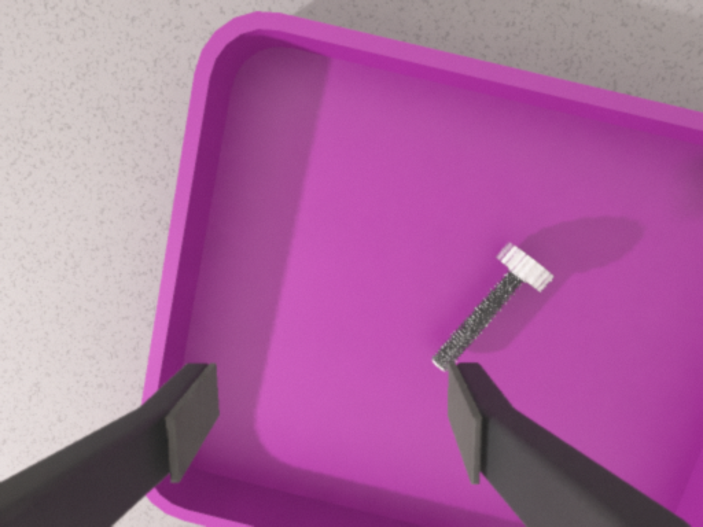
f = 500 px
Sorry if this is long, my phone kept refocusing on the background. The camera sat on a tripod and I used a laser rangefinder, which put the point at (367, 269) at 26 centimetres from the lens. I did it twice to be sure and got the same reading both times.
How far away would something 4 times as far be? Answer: 104 centimetres
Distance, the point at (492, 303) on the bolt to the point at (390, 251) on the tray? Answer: approx. 5.7 centimetres
